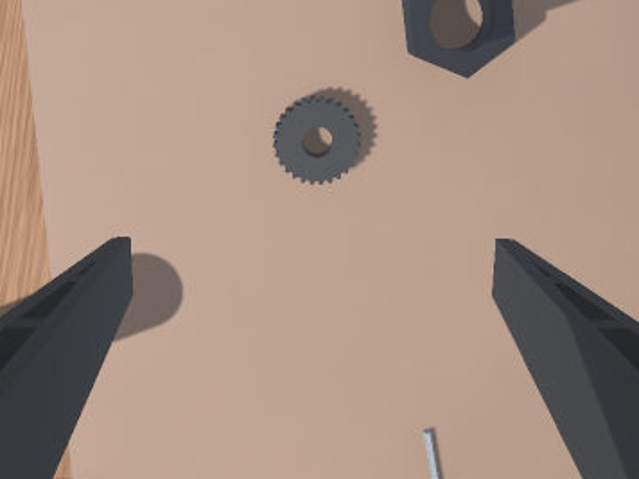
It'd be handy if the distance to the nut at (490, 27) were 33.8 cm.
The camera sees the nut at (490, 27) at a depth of 29.1 cm.
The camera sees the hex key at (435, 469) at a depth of 36.6 cm.
